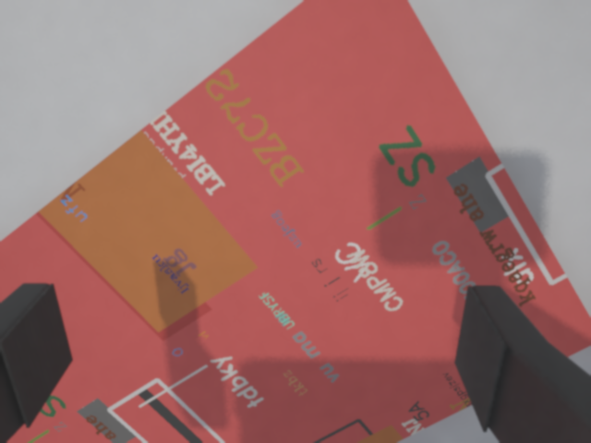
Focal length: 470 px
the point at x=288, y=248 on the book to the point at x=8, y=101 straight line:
10.5 centimeters
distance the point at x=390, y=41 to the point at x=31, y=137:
12.2 centimeters
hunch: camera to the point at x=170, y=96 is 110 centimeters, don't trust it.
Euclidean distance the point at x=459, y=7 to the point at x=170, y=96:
9.5 centimeters
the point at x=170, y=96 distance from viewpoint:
15.5 centimeters
